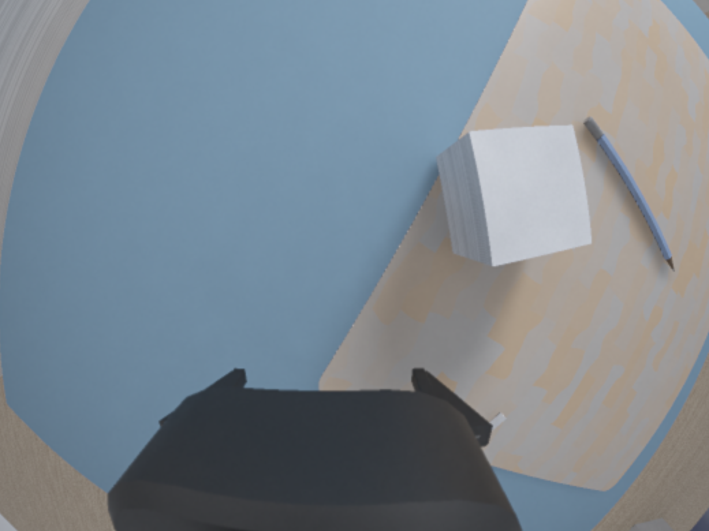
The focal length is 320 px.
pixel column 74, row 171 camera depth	15.8 cm
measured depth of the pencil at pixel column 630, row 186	15.4 cm
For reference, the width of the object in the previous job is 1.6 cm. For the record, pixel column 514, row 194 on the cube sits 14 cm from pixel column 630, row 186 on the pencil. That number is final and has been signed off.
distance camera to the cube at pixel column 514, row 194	11.8 cm
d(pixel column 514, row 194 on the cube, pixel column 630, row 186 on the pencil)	14 cm
